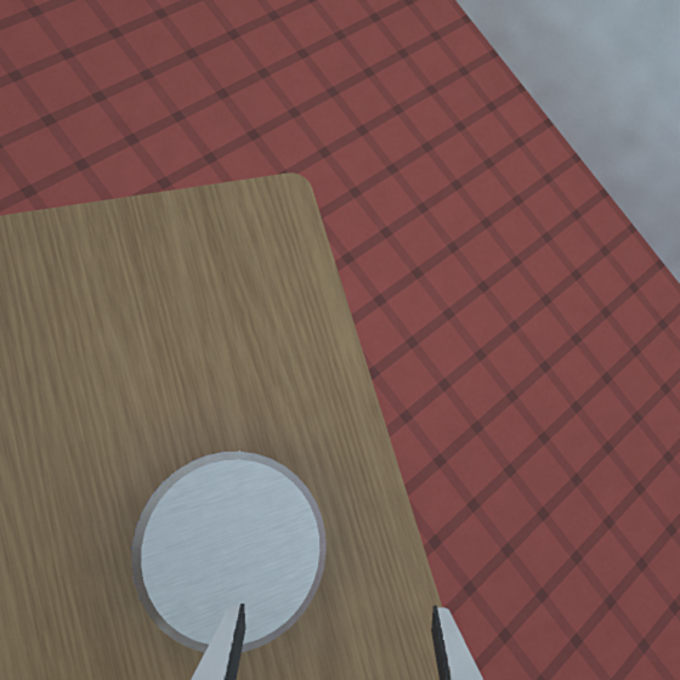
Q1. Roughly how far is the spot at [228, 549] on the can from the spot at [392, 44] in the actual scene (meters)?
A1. 0.325 m

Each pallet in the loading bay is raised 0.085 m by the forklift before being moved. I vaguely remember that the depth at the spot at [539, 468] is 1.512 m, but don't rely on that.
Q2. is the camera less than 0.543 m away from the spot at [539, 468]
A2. yes

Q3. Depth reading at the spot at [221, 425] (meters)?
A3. 0.316 m

